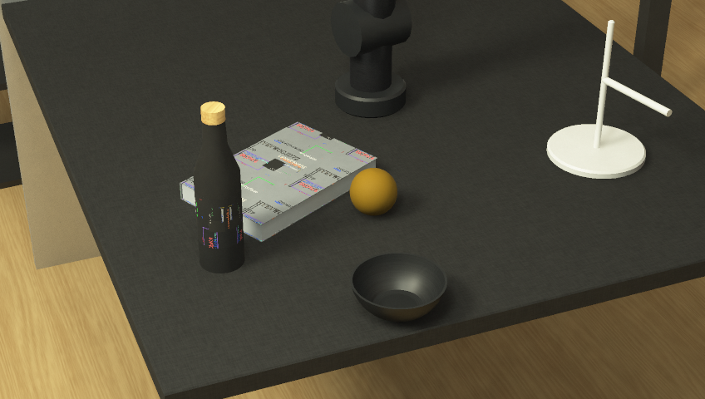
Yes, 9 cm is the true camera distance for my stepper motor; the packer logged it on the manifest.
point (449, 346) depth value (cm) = 255
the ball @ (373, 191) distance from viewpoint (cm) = 180
